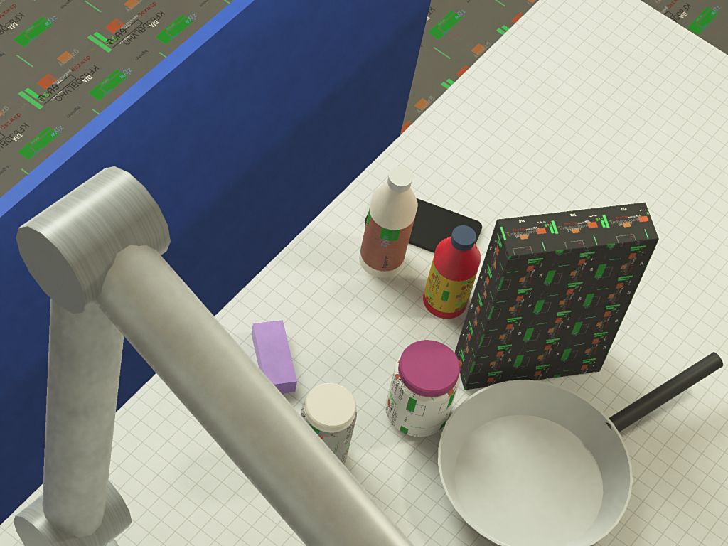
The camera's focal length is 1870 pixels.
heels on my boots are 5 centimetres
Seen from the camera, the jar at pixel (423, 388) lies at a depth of 223 centimetres.
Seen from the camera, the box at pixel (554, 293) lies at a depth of 221 centimetres.
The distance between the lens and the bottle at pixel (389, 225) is 235 centimetres.
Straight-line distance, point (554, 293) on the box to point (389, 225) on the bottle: 25 centimetres.
